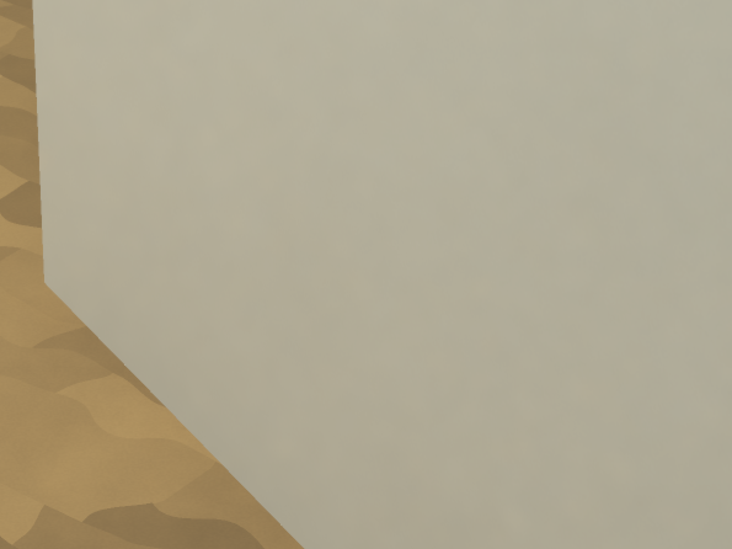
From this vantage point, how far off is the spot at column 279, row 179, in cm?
50.2
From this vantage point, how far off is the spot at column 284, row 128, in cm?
49.4
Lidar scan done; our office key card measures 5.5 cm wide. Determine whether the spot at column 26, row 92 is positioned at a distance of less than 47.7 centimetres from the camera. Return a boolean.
false
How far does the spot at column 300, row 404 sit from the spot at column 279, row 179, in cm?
5.7
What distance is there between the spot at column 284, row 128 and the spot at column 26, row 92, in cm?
28.5
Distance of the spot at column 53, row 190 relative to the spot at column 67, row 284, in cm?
2.9
